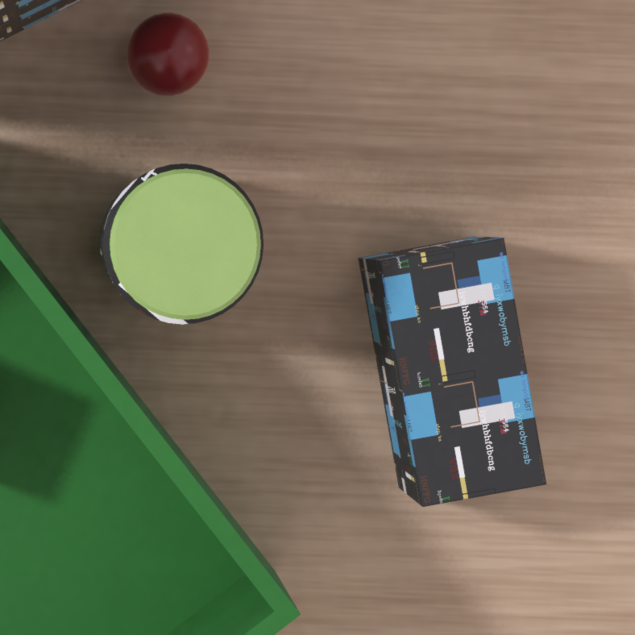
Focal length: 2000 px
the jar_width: 2.9 inches
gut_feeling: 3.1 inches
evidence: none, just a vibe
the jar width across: 2.9 inches
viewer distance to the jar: 36.2 inches
